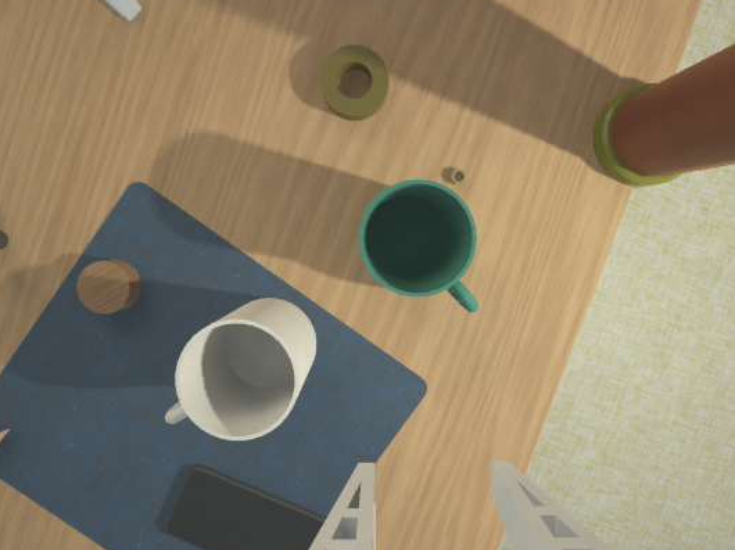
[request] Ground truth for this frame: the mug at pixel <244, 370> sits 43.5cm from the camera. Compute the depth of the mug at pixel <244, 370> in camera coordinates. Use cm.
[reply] 43.5cm.
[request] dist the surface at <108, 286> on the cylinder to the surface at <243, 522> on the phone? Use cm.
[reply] Approx. 25.6cm.
